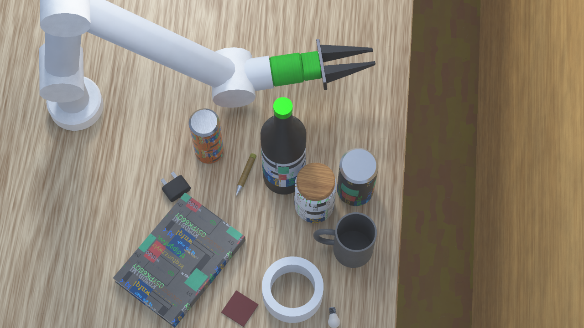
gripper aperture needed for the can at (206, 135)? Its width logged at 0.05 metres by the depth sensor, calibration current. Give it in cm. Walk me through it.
Physical size = 5.0 cm (from the question)
There's nothing to calculate: the width is 5.0 cm.
